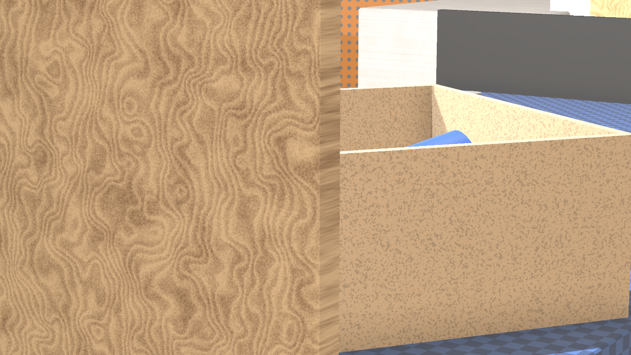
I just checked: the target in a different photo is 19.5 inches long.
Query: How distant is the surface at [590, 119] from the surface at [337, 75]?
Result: roughly 70.6 inches
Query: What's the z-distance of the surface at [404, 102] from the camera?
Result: roughly 62.3 inches
